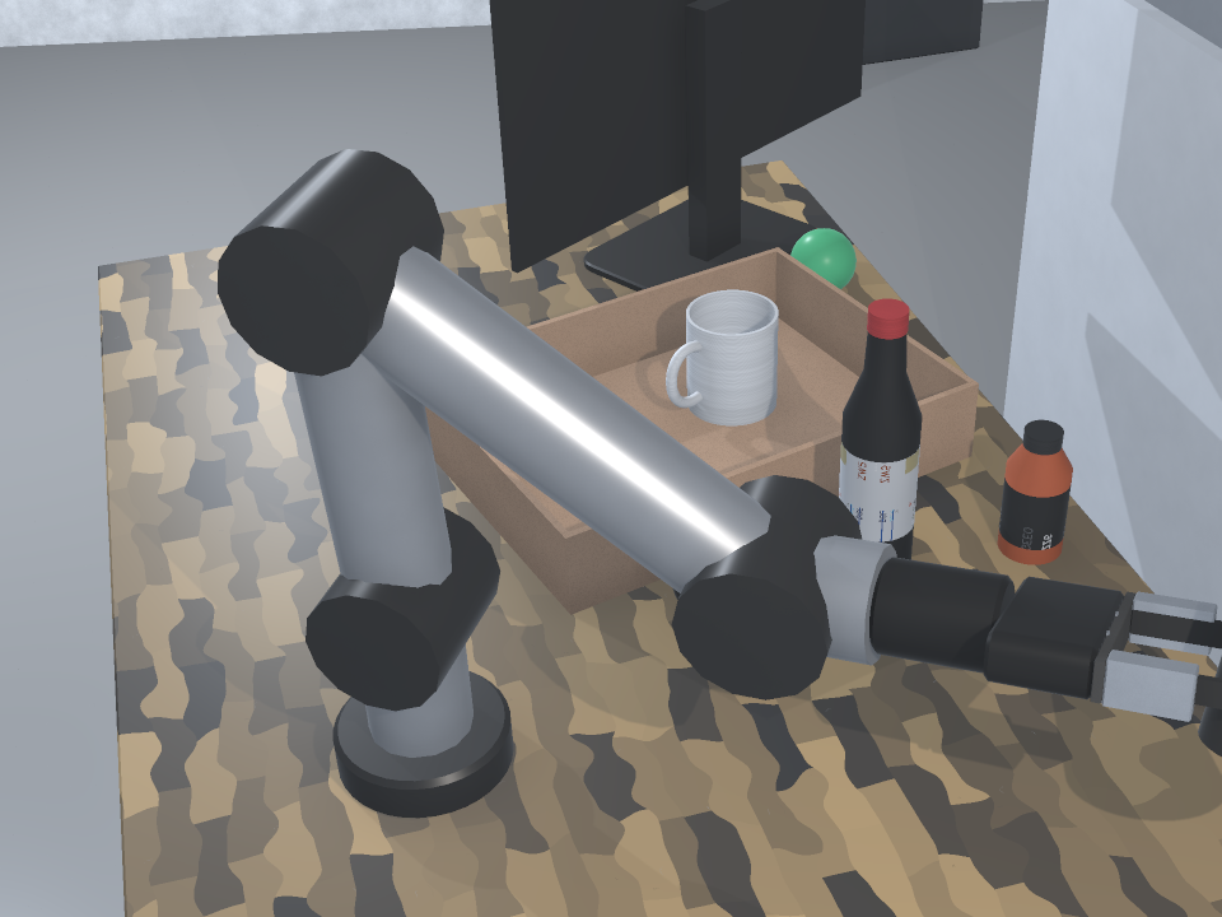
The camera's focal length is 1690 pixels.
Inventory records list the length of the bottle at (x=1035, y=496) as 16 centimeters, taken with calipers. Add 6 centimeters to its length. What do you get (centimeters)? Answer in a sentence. Going by the figure you gave, it's 22 centimeters.
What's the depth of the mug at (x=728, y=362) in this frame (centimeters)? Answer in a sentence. The camera is 203 centimeters from the mug at (x=728, y=362).
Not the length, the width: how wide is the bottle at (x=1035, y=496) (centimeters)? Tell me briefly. 7 centimeters
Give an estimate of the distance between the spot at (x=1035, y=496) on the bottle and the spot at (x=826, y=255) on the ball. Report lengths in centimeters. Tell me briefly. 61 centimeters
